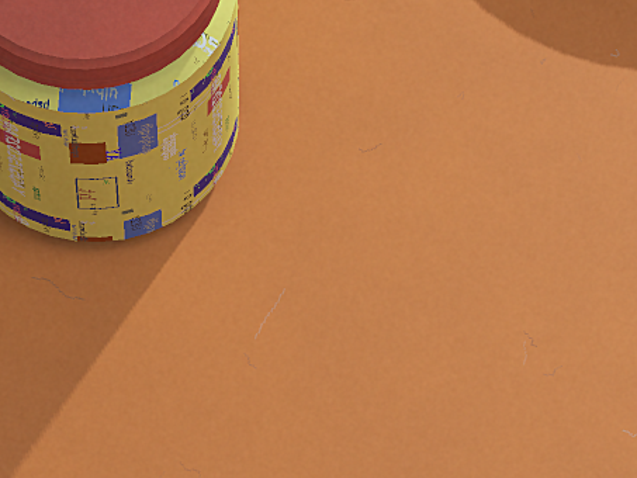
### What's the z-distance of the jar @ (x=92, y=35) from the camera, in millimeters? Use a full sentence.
The camera is separated from the jar @ (x=92, y=35) by 1047 mm.

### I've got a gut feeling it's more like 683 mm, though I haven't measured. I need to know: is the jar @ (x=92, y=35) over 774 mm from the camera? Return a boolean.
True

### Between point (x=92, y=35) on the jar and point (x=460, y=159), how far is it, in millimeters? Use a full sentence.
The direct distance between point (x=92, y=35) on the jar and point (x=460, y=159) works out to 145 mm.

